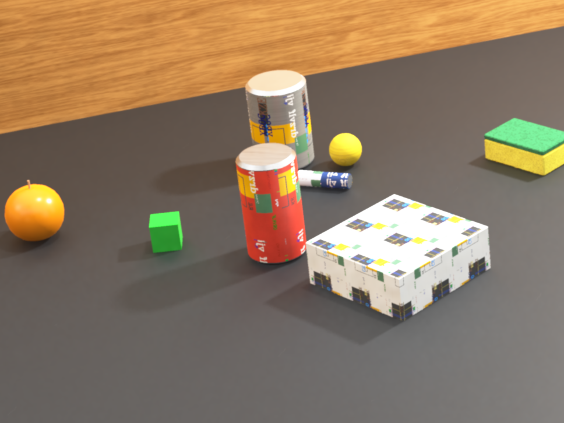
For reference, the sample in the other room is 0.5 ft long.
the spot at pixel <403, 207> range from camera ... 6.2 ft
